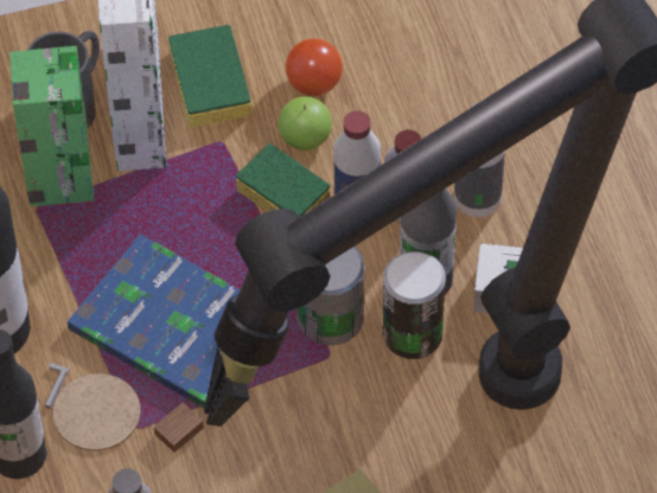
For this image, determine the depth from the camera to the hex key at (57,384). 3.23 meters
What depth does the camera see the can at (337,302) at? 3.19 meters
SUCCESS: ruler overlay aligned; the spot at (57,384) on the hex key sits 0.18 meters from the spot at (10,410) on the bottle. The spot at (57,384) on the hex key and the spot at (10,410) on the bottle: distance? 0.18 meters
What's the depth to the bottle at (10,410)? 3.12 meters
